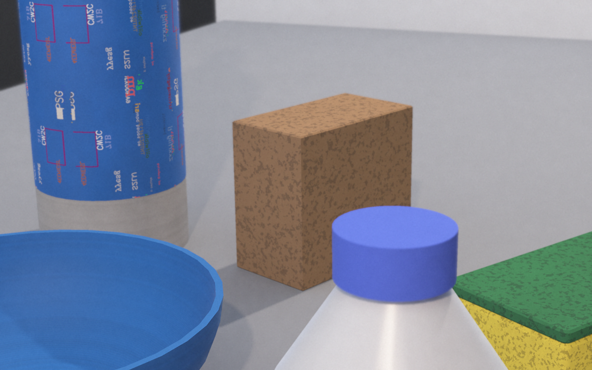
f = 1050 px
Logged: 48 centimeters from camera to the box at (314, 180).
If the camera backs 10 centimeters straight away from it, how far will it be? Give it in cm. 58 centimeters
